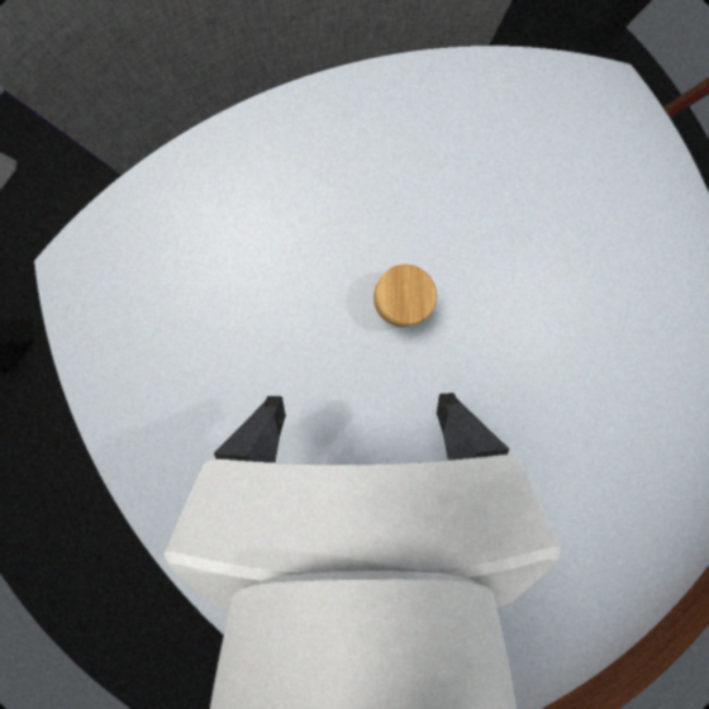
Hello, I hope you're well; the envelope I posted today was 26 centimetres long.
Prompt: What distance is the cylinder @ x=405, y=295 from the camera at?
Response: 17.6 centimetres

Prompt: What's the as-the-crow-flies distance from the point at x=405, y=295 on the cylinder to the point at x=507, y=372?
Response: 9.5 centimetres

